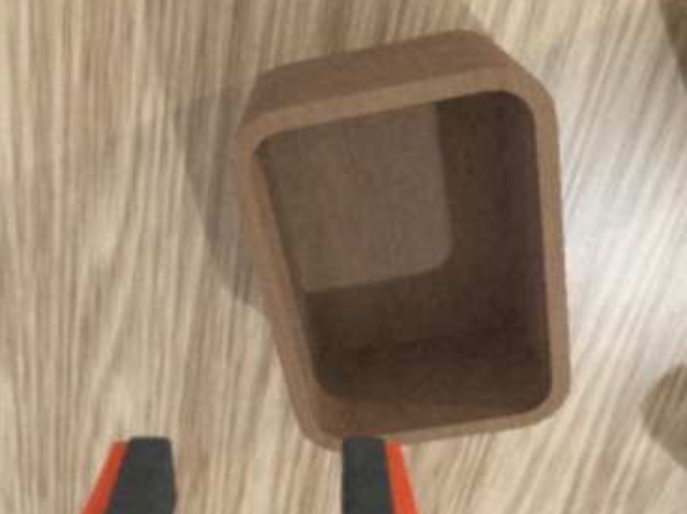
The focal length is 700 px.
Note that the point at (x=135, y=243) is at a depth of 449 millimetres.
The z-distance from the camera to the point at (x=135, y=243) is 449 millimetres.
